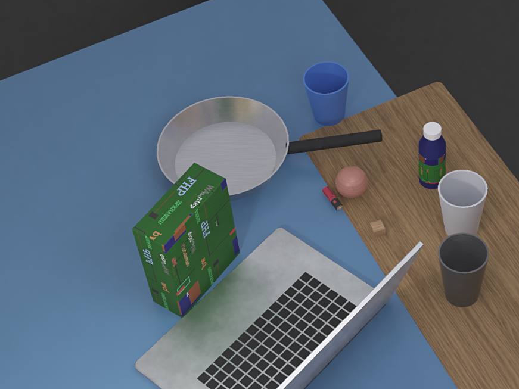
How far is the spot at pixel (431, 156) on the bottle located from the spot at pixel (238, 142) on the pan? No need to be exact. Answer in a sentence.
As the crow flies, the spot at pixel (431, 156) on the bottle to the spot at pixel (238, 142) on the pan is 0.4 m.
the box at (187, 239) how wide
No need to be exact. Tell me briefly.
The box at (187, 239) has a width of 0.2 m.
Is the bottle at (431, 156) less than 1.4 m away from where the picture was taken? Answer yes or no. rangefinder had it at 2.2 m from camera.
No.
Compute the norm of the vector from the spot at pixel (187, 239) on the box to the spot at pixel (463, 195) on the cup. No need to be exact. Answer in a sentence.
Between the spot at pixel (187, 239) on the box and the spot at pixel (463, 195) on the cup, the distance is 0.5 m.
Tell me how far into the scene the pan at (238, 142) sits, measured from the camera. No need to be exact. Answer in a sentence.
The range from the camera to the pan at (238, 142) is 2.4 m.
